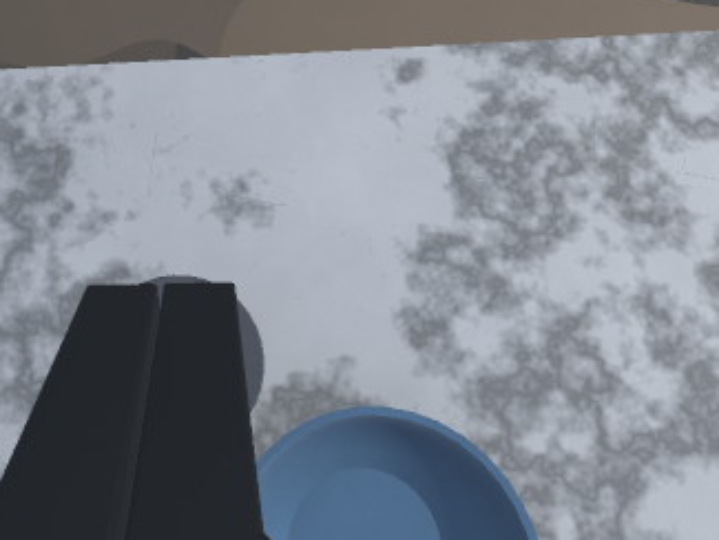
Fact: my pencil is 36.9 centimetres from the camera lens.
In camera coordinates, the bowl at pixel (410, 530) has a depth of 27.3 centimetres.
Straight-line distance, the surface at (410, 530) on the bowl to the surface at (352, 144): 15.7 centimetres.
